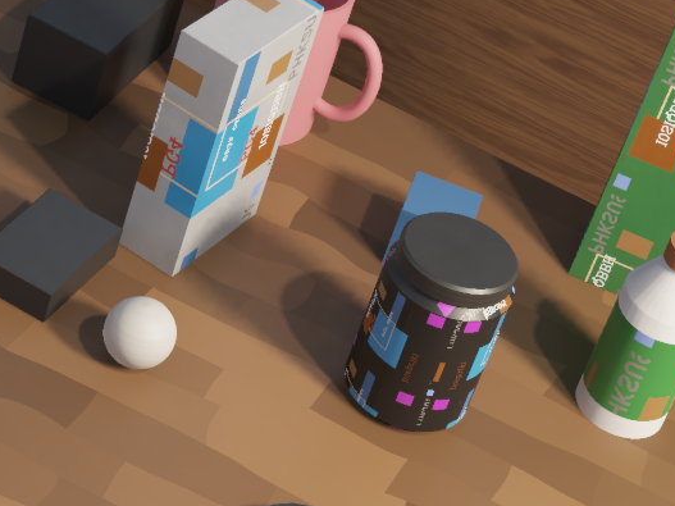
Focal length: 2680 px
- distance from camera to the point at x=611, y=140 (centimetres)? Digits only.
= 219
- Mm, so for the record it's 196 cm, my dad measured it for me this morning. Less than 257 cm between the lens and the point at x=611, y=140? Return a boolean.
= True
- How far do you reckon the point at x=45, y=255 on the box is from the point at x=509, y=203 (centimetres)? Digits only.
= 32
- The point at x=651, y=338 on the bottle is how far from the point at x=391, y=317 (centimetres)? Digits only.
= 15
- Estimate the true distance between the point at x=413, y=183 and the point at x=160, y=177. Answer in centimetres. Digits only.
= 16
